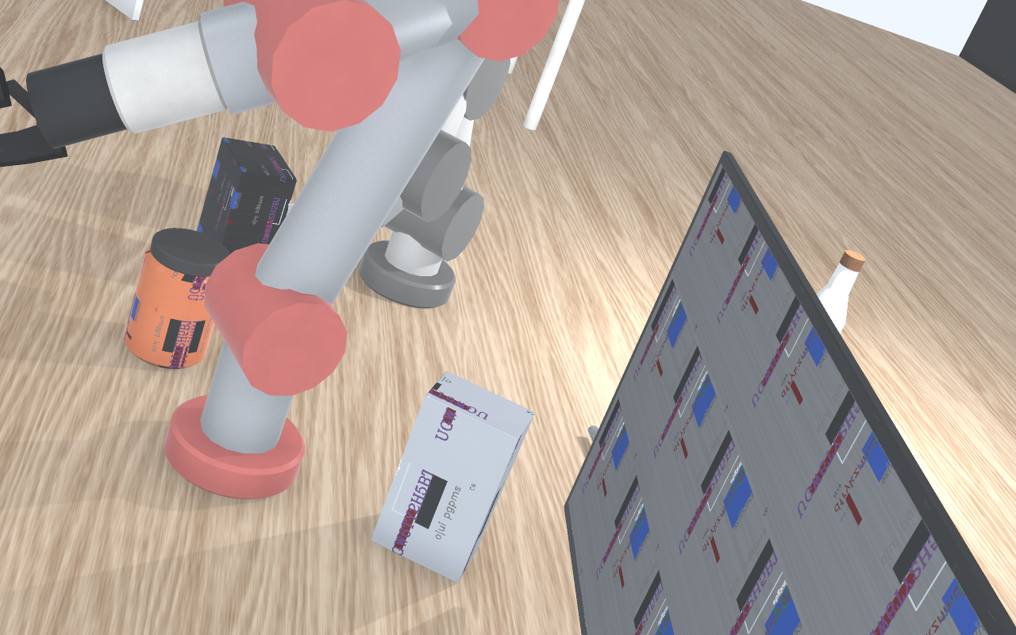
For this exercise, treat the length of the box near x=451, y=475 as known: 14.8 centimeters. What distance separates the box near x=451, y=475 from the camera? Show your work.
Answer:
Physical span ≈ 14.8 cm (as stated)
Opposite edges: (413, 561), (486, 390)
Span in the image = sqrt((486 - 413)^2 + (561 - 390)^2) = 186 px
Focal length ≈ 1280 px
Distance from the camera = focal length * physical span / span in the image = 1280 * 14.8 / 186 = 101.8 cm
